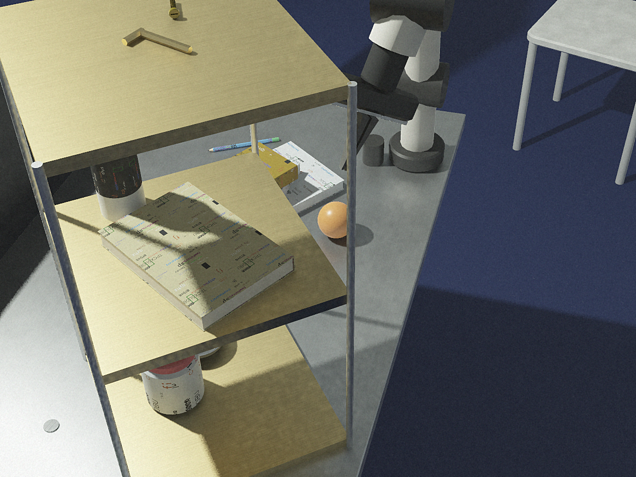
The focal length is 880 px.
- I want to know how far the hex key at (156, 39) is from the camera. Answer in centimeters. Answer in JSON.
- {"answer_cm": 91.5}
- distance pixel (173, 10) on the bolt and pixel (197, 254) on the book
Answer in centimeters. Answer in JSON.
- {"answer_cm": 28.9}
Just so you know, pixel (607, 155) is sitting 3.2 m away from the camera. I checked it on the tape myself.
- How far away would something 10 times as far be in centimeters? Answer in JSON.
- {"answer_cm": 3200}
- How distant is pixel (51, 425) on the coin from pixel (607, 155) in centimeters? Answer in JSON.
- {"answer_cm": 246}
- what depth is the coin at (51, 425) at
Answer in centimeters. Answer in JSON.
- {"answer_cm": 129.6}
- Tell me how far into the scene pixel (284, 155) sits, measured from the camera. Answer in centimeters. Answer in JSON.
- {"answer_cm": 175.3}
